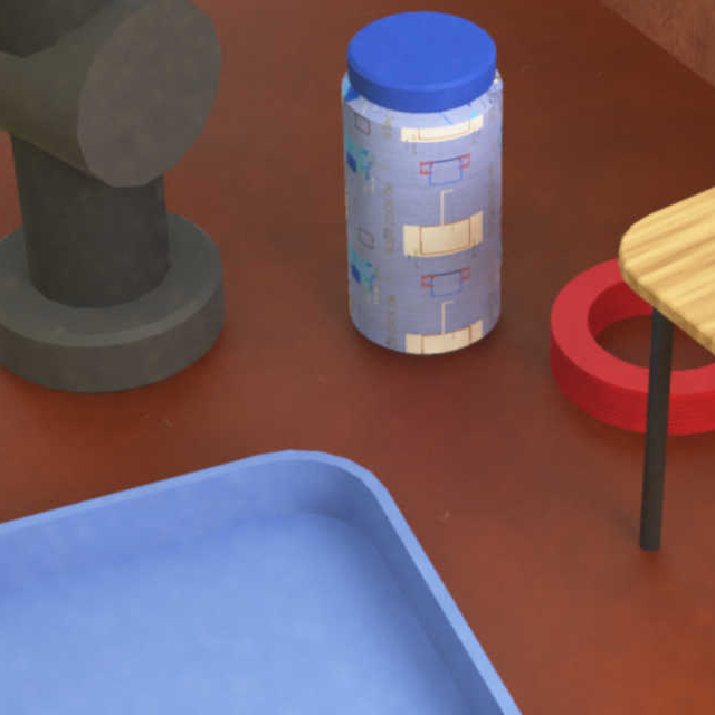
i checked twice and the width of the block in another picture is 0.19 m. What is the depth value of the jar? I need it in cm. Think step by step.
Actual span ≈ 7.2 cm
Opposite edges: (345, 183), (501, 183)
Apparent span = 501 − 345 = 156 px
Focal length ≈ 2470 px
Depth = focal length × actual span ÷ apparent span = 2470 × 7.2 ÷ 156 = 114.0 cm
